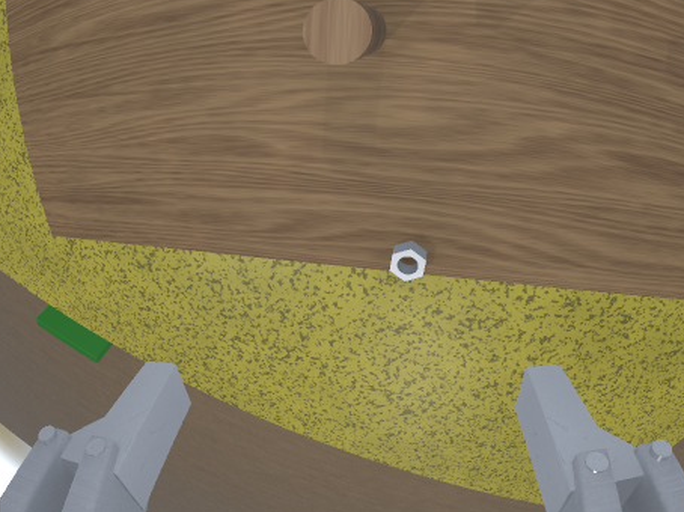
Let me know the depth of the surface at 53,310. 133.2 centimetres
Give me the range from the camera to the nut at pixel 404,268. 23.8 centimetres
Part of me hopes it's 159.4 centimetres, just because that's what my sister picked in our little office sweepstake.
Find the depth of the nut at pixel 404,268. 23.8 centimetres
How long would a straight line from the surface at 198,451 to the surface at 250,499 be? 53.6 centimetres
